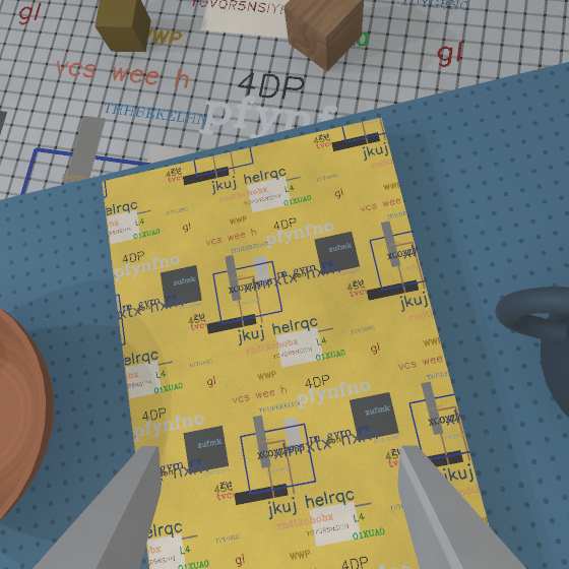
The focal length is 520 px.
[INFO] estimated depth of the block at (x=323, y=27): 27.7 cm
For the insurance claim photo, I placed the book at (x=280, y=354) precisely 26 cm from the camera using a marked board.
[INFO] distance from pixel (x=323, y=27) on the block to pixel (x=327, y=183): 8.4 cm
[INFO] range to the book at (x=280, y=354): 26 cm
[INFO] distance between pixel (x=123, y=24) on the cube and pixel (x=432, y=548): 30.5 cm
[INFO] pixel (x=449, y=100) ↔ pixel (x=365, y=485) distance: 21.3 cm
